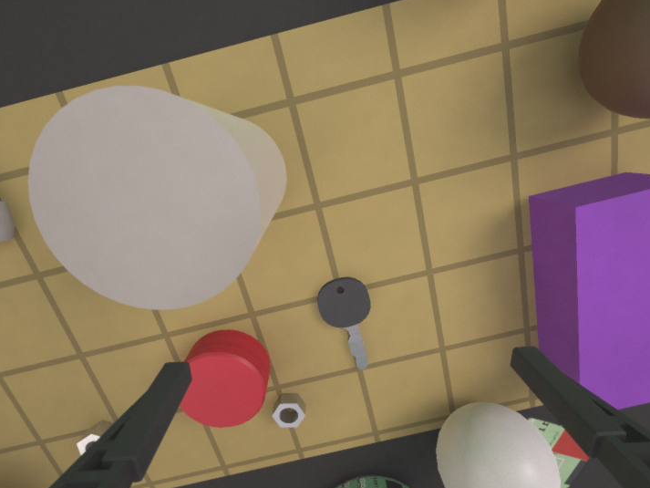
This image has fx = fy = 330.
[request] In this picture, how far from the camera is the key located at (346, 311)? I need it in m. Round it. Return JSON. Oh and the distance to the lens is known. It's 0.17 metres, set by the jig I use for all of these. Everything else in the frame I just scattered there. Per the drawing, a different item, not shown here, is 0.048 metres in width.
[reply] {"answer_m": 0.17}
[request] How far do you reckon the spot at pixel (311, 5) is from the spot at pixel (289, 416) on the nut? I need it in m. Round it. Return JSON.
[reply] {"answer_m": 0.2}
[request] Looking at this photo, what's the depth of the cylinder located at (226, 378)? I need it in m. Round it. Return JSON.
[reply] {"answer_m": 0.16}
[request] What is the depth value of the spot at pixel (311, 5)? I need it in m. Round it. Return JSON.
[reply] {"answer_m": 0.13}
